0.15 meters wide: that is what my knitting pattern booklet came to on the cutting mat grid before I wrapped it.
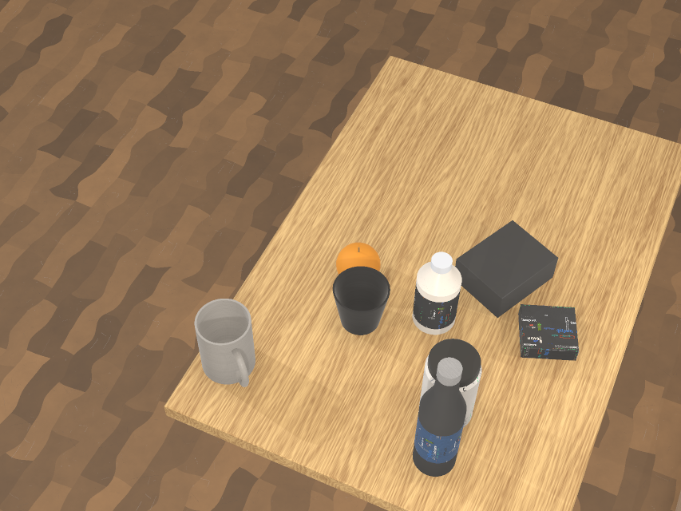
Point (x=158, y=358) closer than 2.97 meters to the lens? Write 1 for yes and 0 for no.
1
